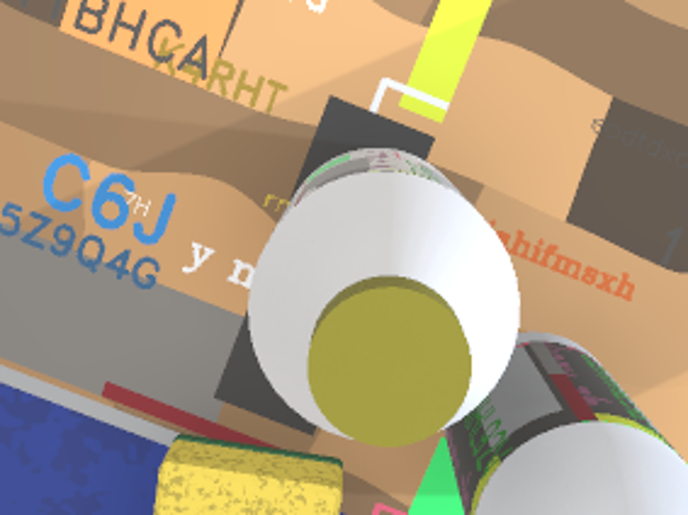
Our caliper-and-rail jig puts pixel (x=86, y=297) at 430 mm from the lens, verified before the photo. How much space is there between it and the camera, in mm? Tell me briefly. You said it's 430 mm.
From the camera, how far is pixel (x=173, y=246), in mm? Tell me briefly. That's 427 mm.
